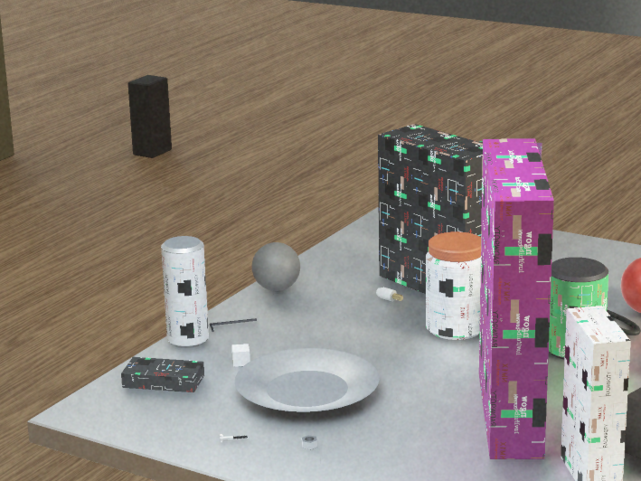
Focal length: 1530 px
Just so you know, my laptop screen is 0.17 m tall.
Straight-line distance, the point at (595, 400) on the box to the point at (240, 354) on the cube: 0.51 m.
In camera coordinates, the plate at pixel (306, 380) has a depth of 1.83 m.
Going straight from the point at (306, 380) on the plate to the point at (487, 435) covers 0.25 m.
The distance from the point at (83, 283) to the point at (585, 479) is 2.66 m.
